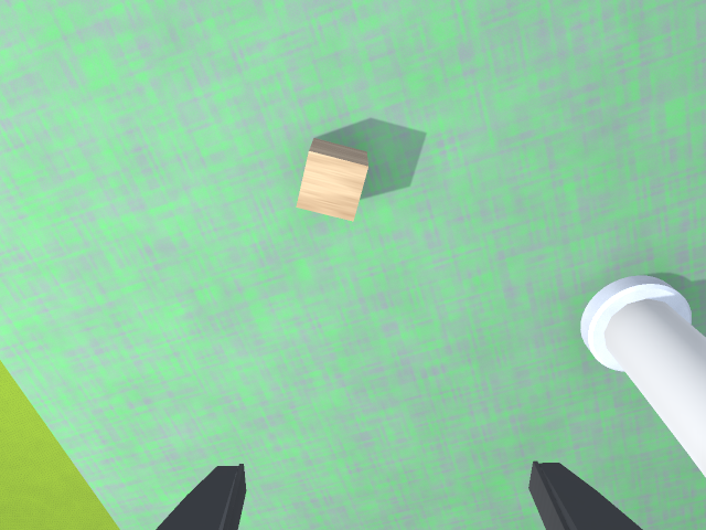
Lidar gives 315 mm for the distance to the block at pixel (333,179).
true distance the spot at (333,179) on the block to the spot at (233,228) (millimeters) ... 96
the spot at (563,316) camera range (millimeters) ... 400
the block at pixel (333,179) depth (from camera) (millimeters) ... 315
